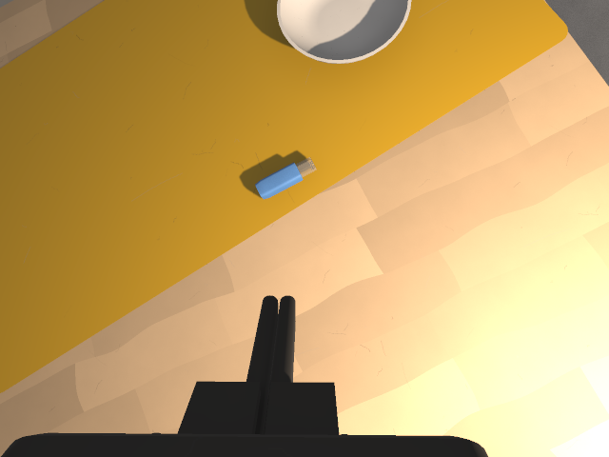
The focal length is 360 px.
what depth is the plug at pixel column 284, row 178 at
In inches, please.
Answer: 12.8
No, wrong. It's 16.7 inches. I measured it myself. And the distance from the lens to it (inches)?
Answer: 16.7
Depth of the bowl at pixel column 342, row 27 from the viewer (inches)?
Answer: 18.2
